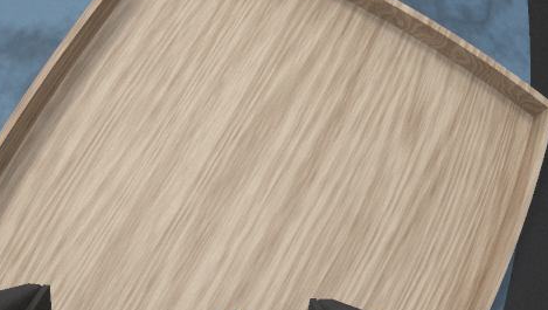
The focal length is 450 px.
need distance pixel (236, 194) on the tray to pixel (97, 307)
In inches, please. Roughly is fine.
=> 2 inches
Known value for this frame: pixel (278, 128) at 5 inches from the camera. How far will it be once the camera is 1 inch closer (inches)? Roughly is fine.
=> 4 inches
